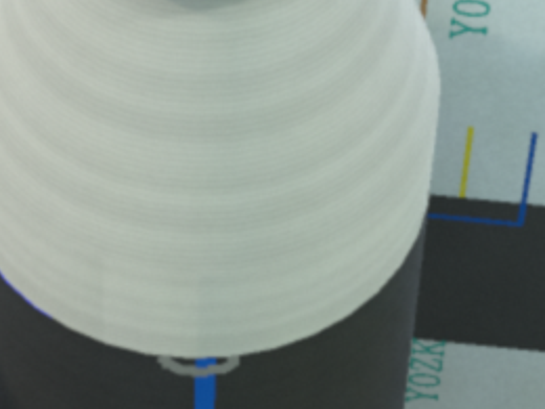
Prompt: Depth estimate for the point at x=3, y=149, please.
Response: approx. 0.268 metres

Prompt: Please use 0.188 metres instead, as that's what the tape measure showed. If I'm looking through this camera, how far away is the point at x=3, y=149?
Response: 0.188 metres

